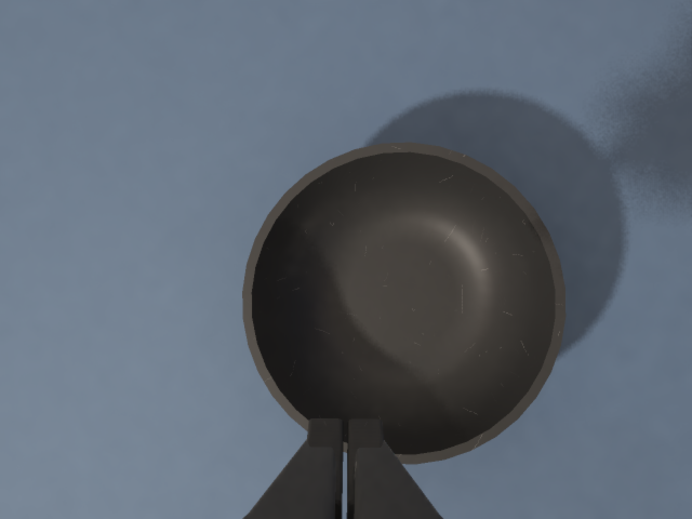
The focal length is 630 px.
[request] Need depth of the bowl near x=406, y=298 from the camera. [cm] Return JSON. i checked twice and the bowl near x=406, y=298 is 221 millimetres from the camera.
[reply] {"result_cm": 22.1}
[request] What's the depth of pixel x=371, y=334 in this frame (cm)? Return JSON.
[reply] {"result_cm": 22.3}
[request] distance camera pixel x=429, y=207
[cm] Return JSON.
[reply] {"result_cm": 21.5}
